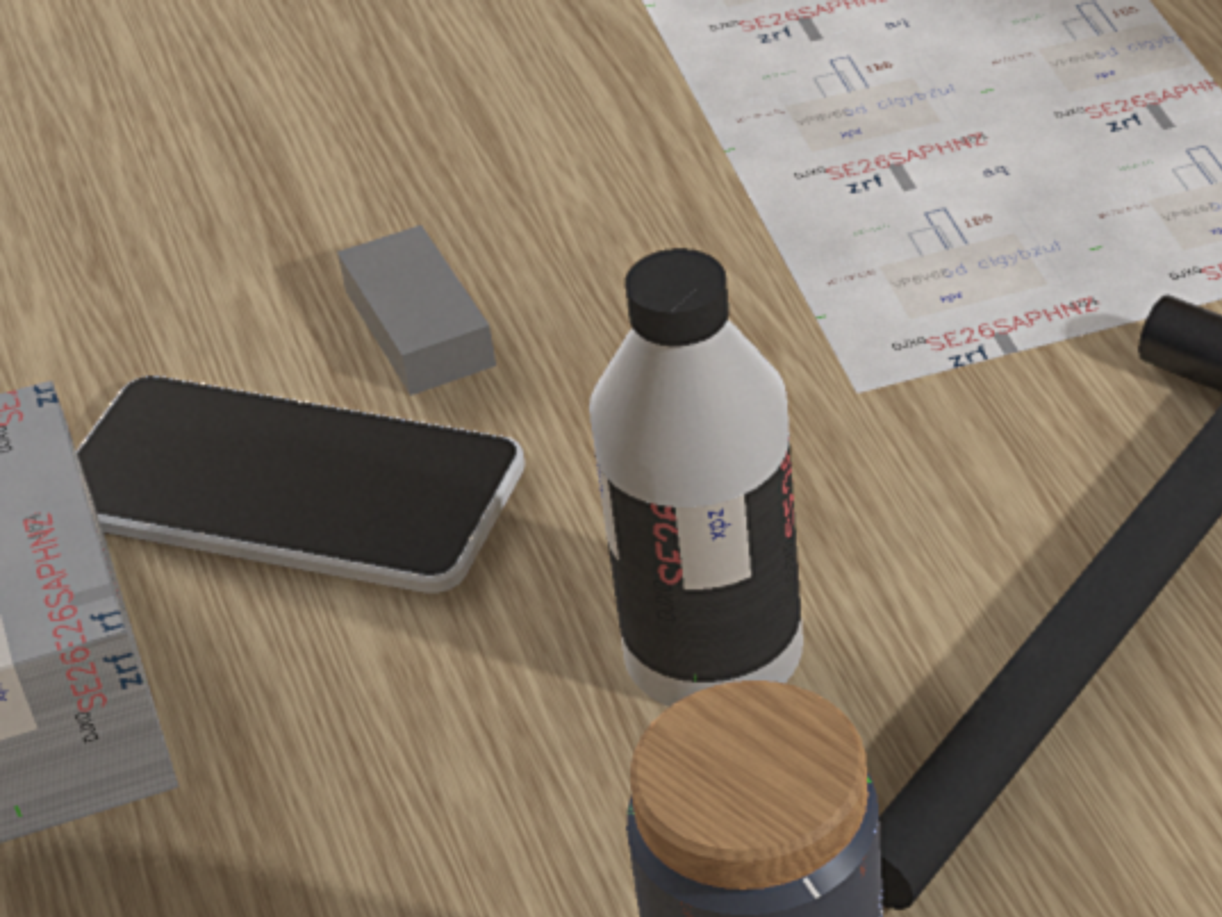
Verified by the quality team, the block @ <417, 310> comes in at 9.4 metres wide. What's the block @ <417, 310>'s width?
Roughly 0.038 metres. The 9.4 metres figure must have the wrong number or unit.
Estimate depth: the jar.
About 0.638 metres.
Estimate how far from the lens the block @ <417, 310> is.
Looks like 0.966 metres.
